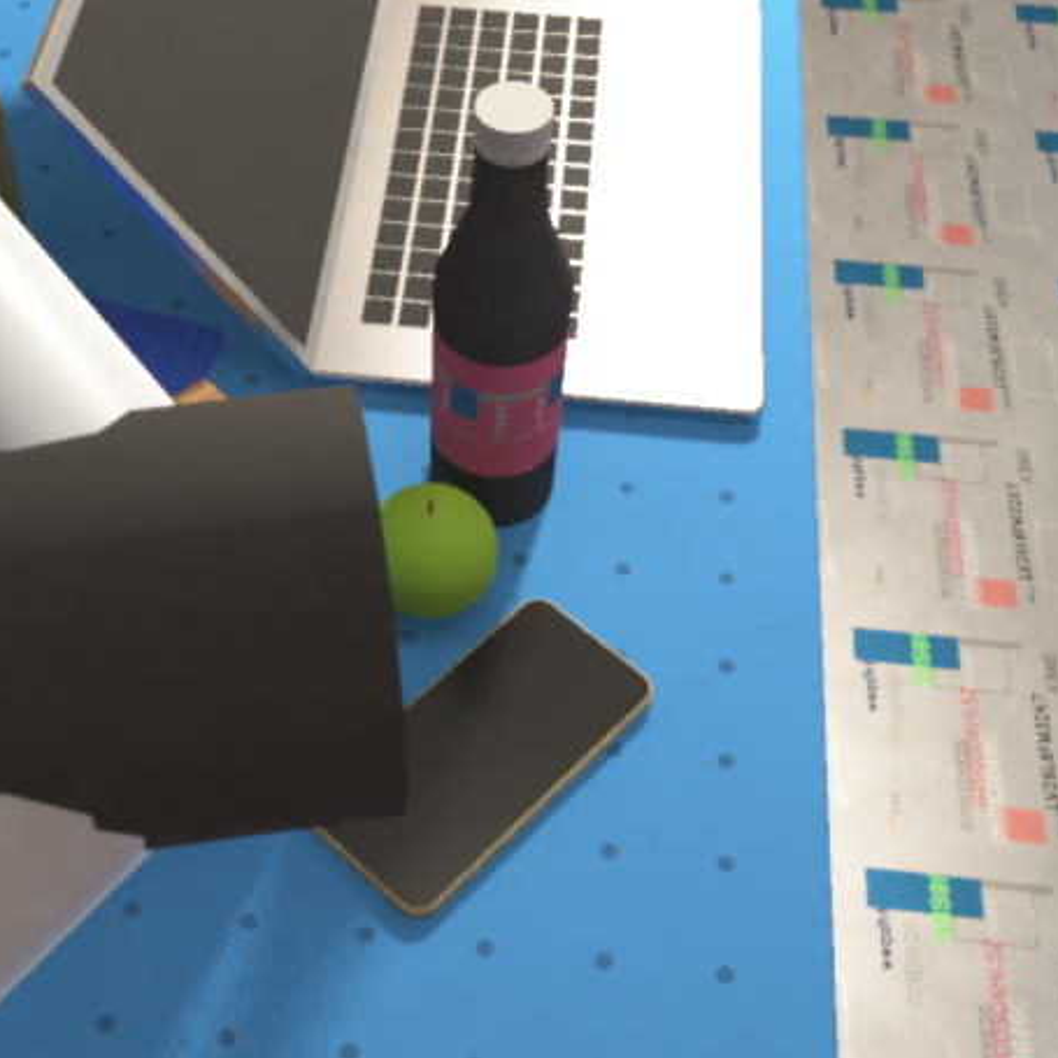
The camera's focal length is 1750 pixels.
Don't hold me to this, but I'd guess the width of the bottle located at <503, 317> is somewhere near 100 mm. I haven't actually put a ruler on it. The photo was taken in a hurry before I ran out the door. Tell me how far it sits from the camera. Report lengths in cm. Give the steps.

Actual size ≈ 5.7 cm
Opposite edges: (432, 302), (570, 306)
Apparent size = √((570 - 432)² + (306 - 302)²) = 138 px
Distance = focal length × actual size / apparent size = 1750 × 5.7 / 138 = 72.3 cm
